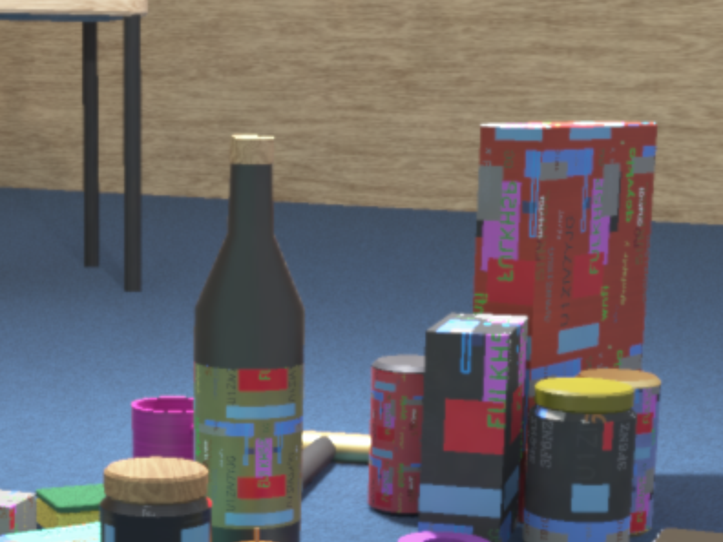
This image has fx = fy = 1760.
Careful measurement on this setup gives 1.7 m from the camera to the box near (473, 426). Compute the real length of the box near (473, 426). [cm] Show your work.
Depth: about 170.0 cm (given)
Edge pixels: (466, 534), (477, 315)
Size in pixels = sqrt((477 - 466)^2 + (534 - 315)^2) = 219 px
Real size = depth * size in pixels / focal length = 170.0 * 219 / 1760 = 21.2 cm
